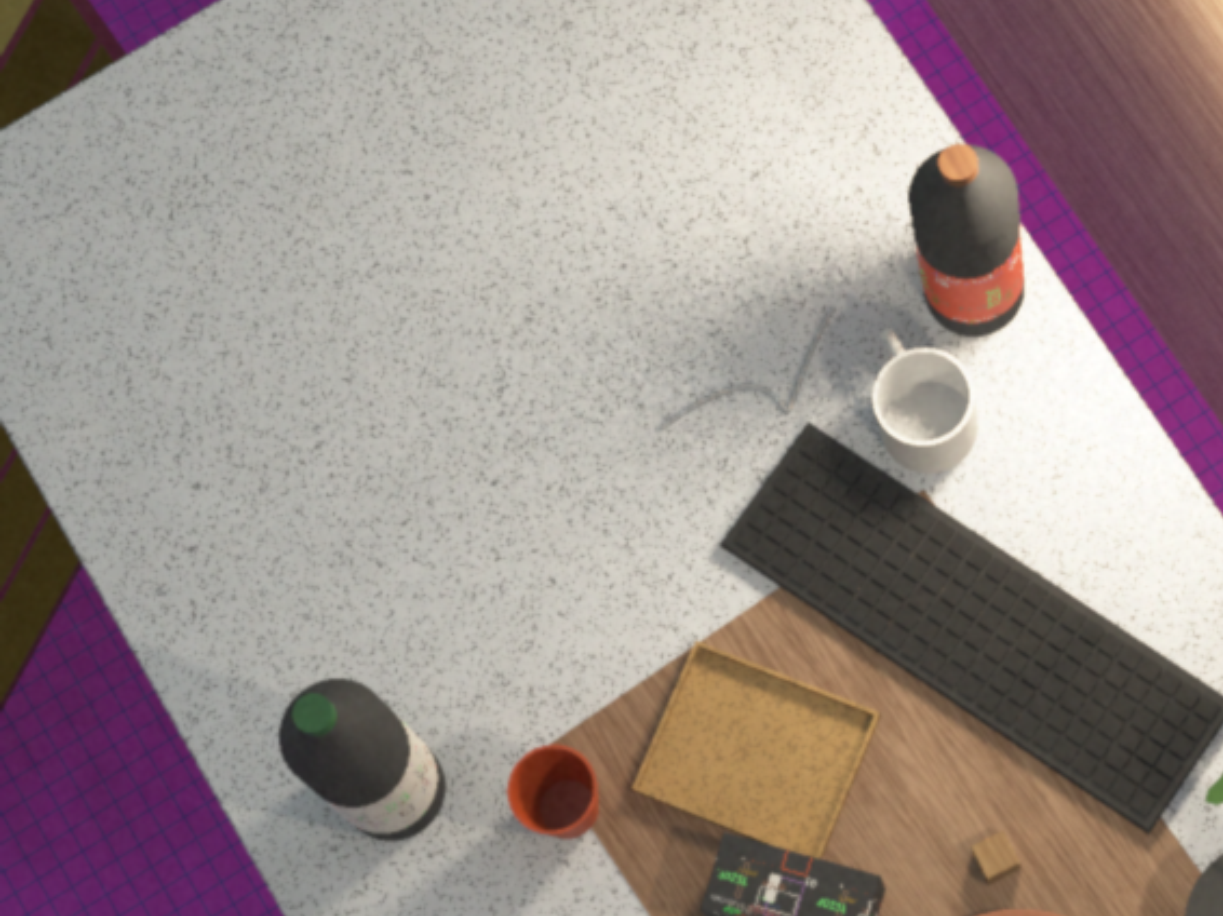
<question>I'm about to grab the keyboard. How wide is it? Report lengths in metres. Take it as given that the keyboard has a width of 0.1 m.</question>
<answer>0.1m</answer>
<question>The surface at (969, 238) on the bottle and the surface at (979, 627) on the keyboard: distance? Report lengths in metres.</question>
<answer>around 0.27m</answer>
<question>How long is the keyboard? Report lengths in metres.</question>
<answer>around 0.33m</answer>
